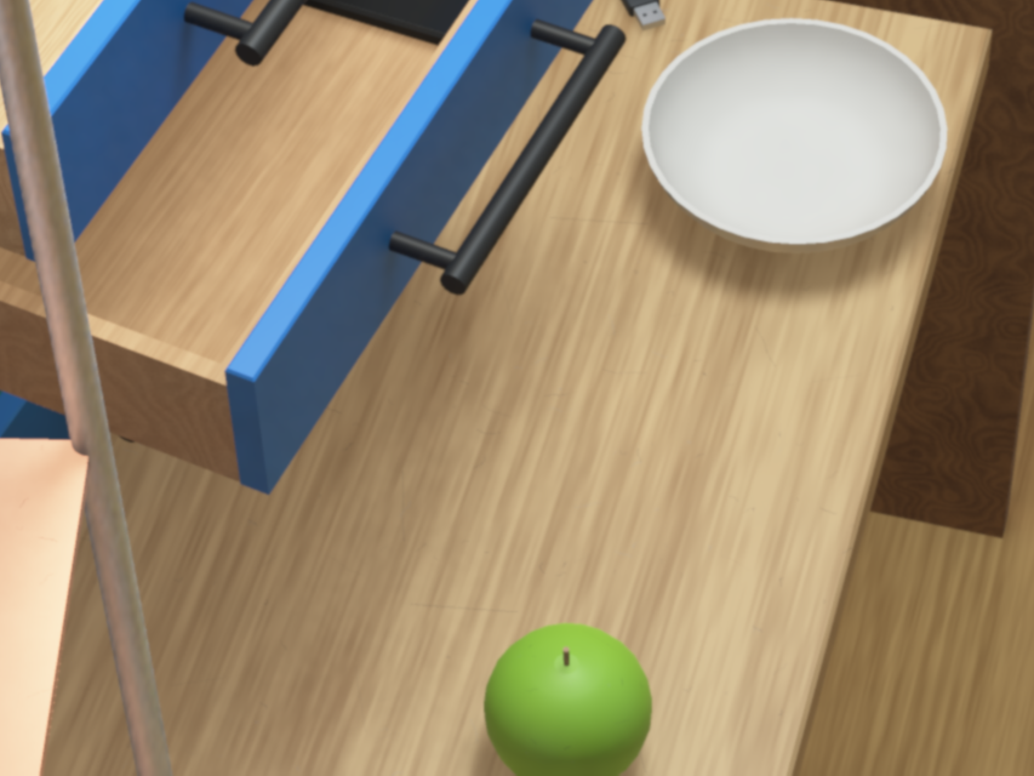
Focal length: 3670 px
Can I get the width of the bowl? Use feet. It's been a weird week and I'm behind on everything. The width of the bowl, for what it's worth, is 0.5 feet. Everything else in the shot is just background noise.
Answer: 0.5 feet.
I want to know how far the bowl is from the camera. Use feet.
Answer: Around 6.2 feet.
